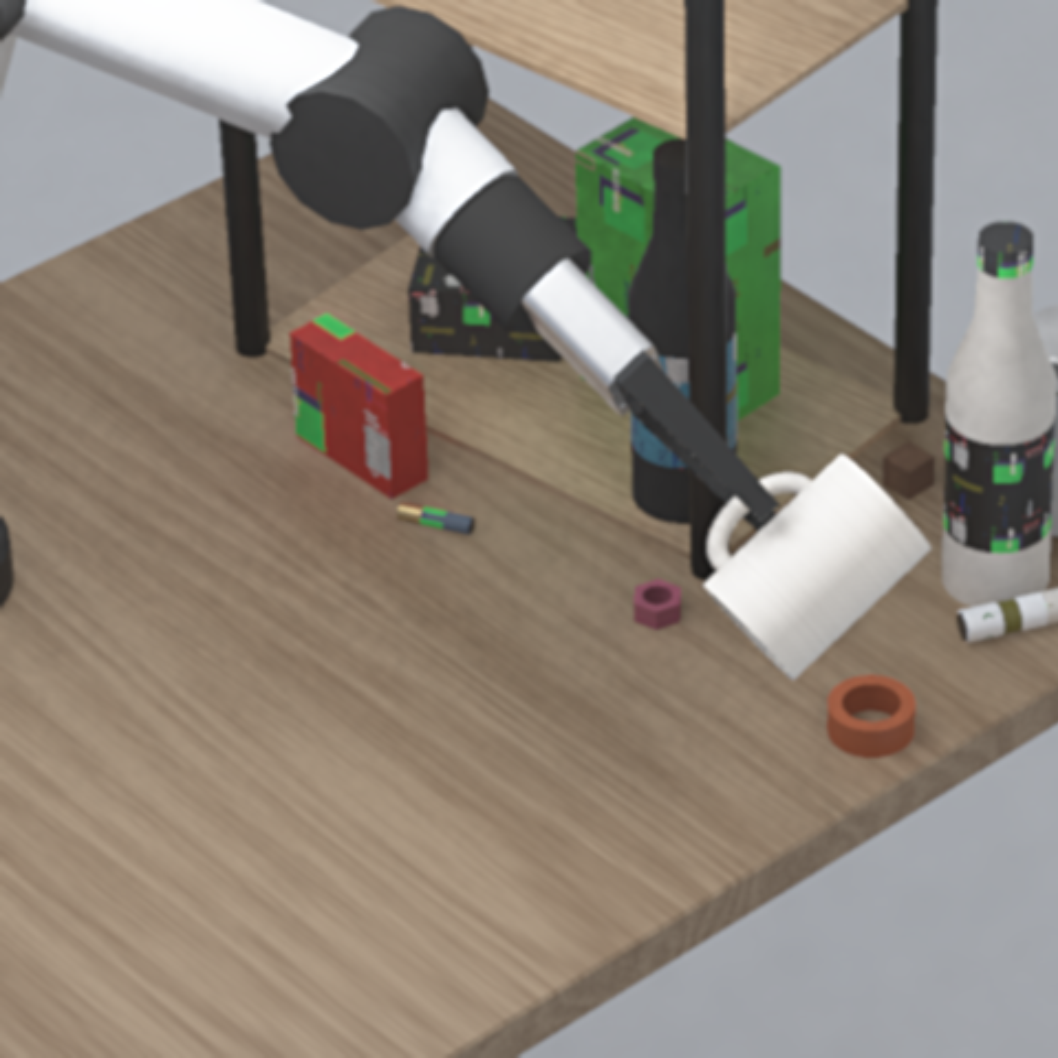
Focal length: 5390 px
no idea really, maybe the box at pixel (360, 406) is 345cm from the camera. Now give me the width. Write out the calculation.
Distance from the camera ≈ 306.6 cm
Endpoints: (290, 360), (426, 450)
Size in the image = √((426 - 290)² + (450 - 360)²) = 163 px
Actual size = distance from the camera · size in the image / focal length = 306.6 · 163 / 5390 = 9.3 cm
